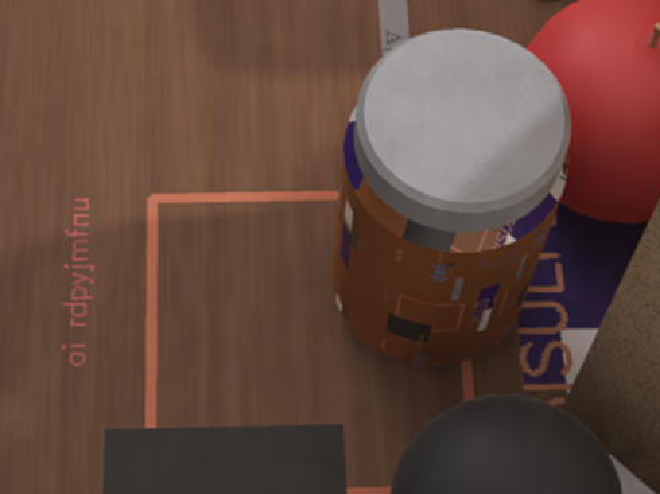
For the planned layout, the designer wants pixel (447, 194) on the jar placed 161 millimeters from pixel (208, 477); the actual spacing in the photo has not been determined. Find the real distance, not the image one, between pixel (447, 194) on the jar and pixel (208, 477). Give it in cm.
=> 13 centimetres
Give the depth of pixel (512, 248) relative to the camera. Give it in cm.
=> 44.3 centimetres
